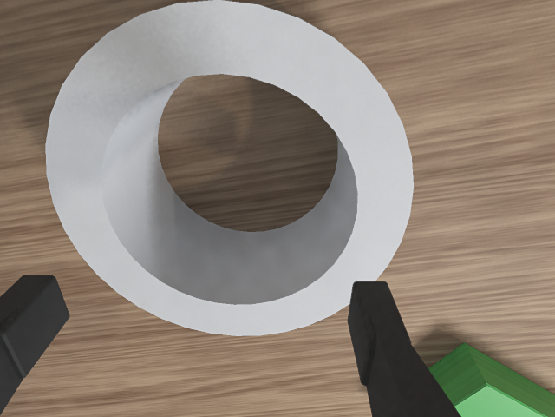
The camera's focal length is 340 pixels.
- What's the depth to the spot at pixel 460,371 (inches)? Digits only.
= 7.2
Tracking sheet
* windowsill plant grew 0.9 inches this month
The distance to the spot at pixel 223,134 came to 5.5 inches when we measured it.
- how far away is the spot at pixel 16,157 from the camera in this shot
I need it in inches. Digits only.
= 5.8
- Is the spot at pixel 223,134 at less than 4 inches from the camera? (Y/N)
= N
